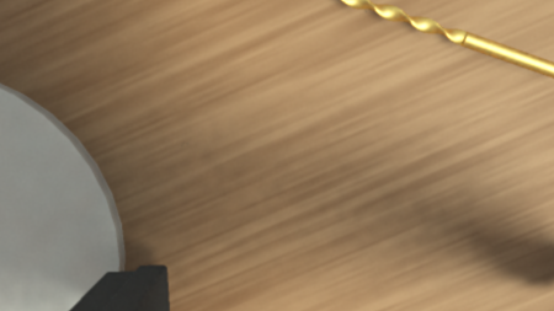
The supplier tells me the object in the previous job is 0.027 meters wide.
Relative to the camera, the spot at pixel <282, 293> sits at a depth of 0.122 meters.
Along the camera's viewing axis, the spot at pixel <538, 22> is 0.11 meters out.
